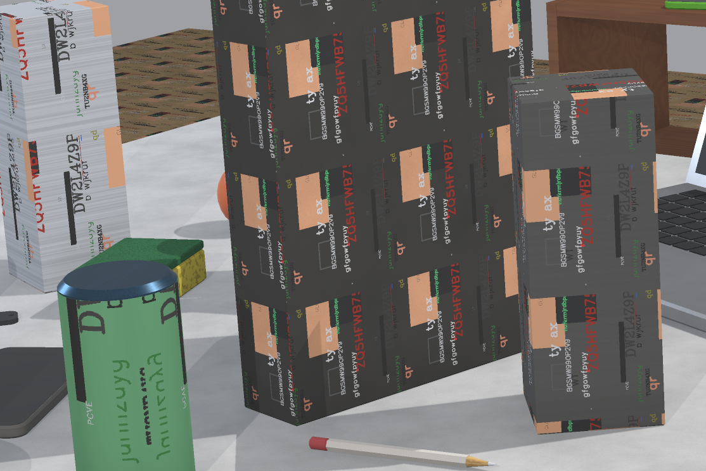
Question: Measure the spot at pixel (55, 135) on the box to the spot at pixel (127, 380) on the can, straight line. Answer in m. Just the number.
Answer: 0.45

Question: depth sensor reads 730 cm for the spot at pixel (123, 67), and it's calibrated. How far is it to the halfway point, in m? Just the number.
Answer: 3.65

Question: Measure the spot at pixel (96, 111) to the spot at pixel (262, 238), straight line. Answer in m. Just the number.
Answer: 0.36

